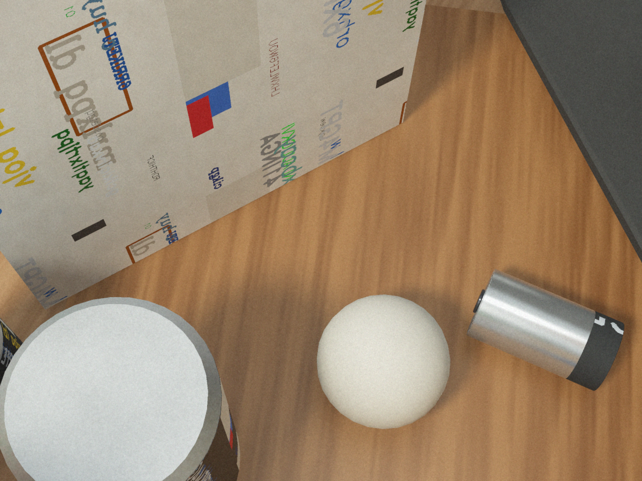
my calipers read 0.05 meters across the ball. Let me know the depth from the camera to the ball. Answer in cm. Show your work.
True size: about 5.0 cm (from the question)
Opposite edges: (336, 314), (430, 409)
Size in pixels = sqrt((430 - 336)^2 + (409 - 314)^2) = 134 px
Focal length: about 910 px
Depth = focal length * true size / size in pixels = 910 * 5.0 / 134 = 34.0 cm
